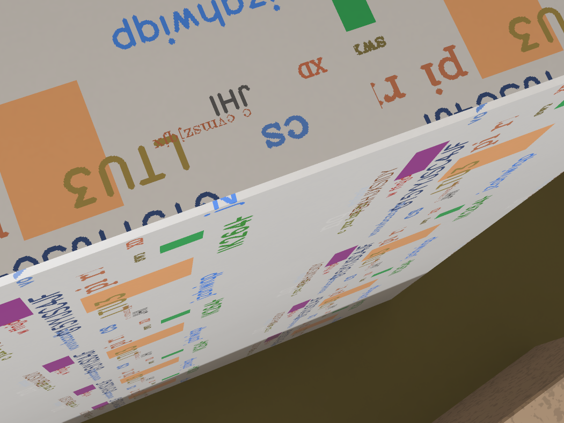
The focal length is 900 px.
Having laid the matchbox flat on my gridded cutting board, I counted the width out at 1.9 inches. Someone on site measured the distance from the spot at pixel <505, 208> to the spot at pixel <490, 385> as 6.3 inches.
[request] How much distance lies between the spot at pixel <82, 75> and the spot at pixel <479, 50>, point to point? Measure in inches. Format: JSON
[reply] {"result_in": 2.5}
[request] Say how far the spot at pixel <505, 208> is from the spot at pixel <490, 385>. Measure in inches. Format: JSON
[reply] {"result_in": 6.3}
